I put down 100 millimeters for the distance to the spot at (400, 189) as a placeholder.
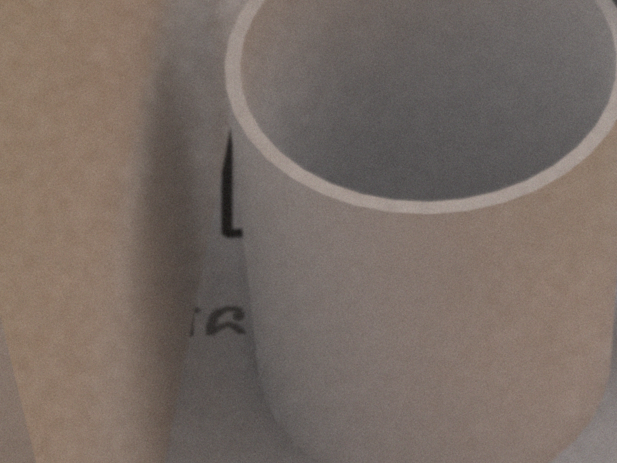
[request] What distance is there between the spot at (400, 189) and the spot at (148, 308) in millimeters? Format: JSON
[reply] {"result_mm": 85}
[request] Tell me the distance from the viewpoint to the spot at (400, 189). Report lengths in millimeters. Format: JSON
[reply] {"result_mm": 562}
